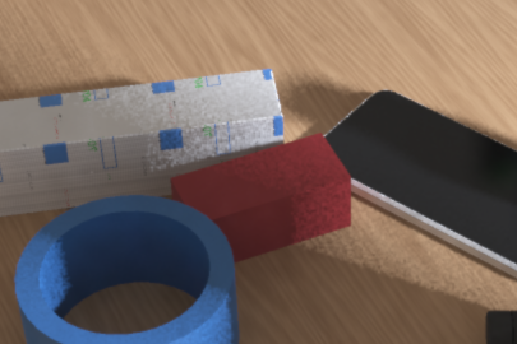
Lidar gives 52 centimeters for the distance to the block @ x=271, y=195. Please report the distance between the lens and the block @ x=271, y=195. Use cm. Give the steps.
Depth ~ 52.0 cm (from the question)
So the depth is 52.0 cm.
